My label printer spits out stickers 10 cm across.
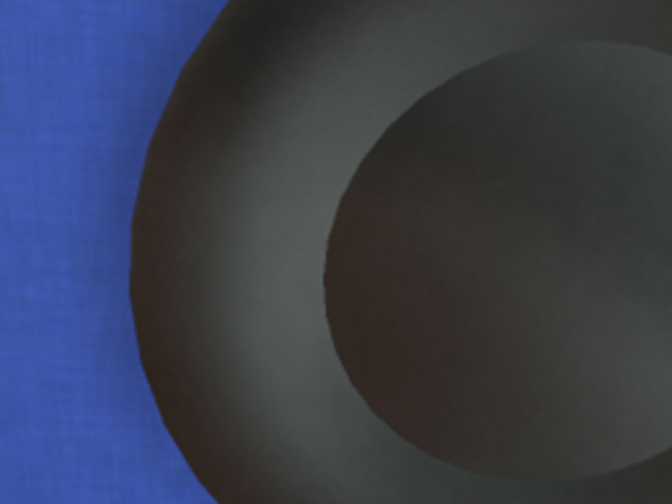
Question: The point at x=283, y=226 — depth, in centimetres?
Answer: Approx. 22.9 cm.

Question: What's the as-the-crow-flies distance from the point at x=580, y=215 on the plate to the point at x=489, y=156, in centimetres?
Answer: Approx. 3.2 cm.

